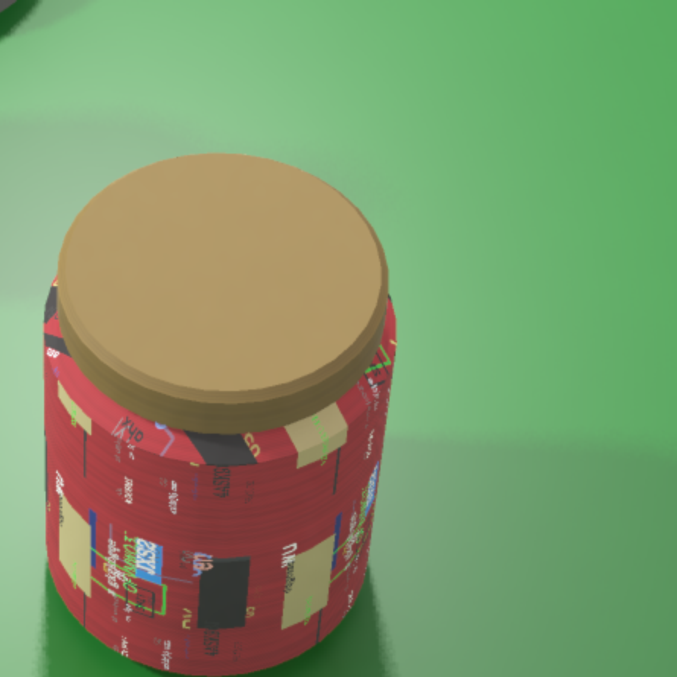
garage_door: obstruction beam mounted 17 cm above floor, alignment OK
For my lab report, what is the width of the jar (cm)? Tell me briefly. 8 cm wide.
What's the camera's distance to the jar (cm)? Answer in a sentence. I'd estimate 66.6 cm.
